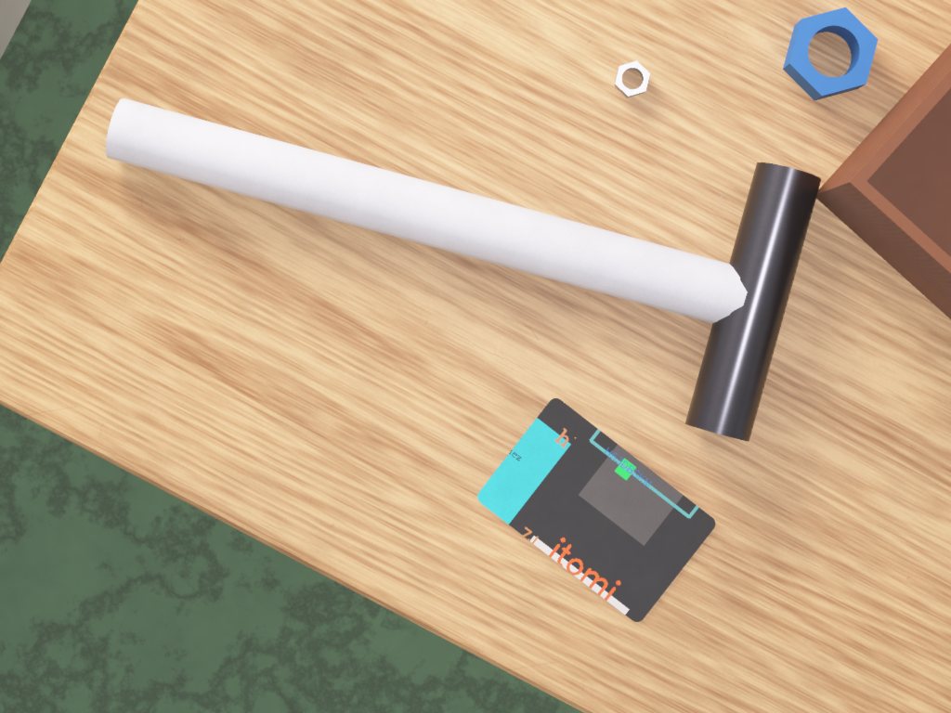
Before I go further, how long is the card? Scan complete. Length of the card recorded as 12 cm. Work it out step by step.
Real size = 12.0 cm (your figure)
Answer: 12.0 cm
